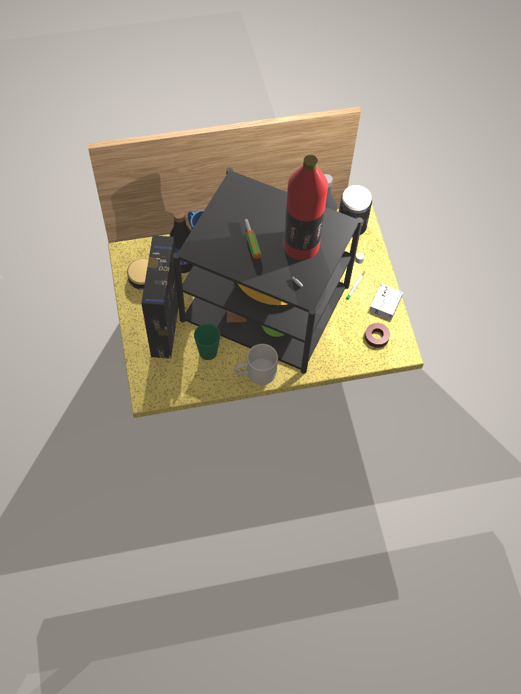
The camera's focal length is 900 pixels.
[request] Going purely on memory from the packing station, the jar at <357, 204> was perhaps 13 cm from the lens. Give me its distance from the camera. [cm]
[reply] Roughly 244 cm
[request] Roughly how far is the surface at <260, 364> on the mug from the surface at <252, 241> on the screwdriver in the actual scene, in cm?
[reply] Roughly 36 cm
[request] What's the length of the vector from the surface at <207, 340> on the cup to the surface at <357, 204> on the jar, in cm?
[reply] Roughly 56 cm
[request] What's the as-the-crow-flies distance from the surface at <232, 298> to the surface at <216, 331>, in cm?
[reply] Roughly 10 cm
